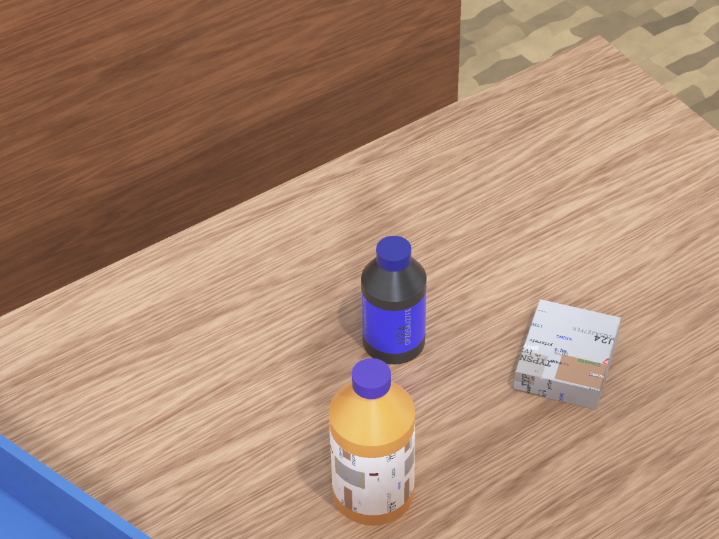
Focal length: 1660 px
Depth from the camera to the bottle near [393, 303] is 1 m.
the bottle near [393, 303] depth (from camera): 1 m
